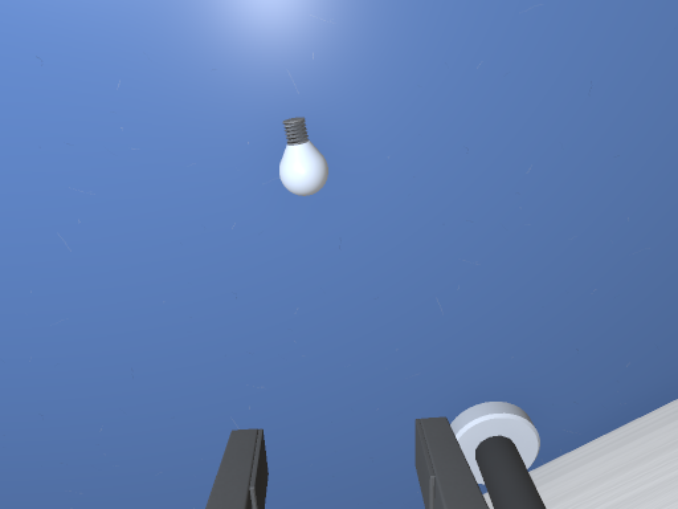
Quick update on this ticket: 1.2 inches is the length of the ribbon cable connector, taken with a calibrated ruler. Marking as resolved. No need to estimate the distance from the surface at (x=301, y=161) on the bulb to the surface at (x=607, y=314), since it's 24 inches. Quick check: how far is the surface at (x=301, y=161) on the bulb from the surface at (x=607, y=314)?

24 inches

